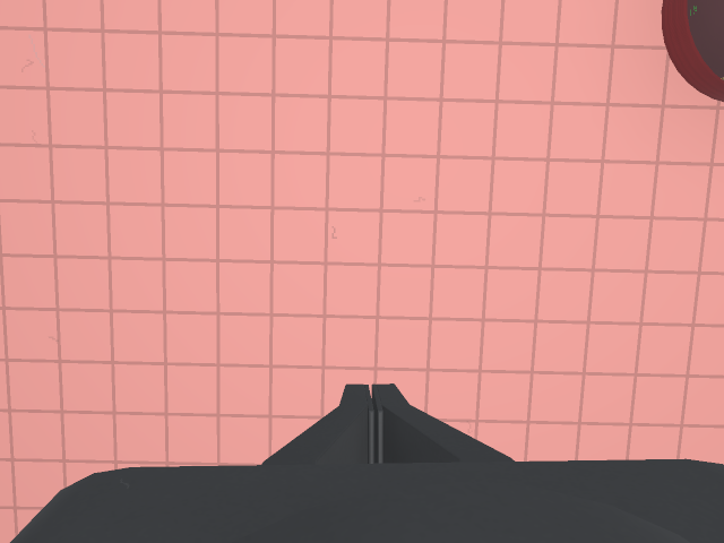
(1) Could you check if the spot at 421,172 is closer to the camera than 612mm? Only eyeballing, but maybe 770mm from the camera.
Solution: yes
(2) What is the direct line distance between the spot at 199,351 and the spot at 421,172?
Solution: 114mm
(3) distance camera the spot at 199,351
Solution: 215mm
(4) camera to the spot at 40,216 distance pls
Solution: 205mm
